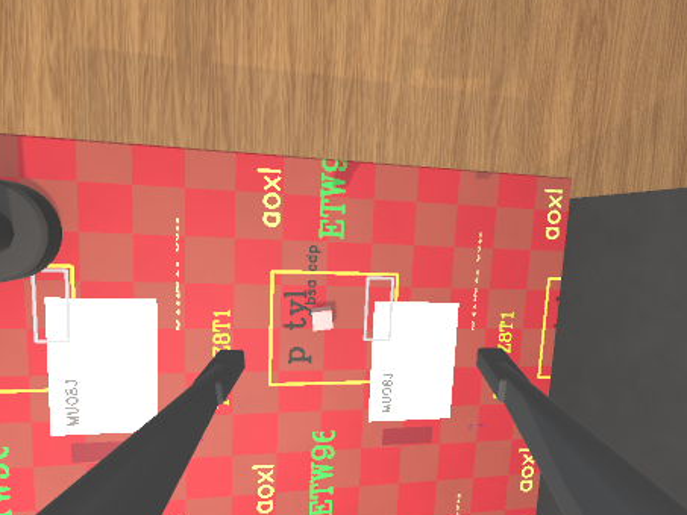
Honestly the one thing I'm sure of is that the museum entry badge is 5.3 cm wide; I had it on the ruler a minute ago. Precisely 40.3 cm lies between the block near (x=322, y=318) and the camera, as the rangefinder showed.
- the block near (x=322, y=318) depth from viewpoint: 40.3 cm
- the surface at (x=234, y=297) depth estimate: 41.2 cm
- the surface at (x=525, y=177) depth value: 43.2 cm
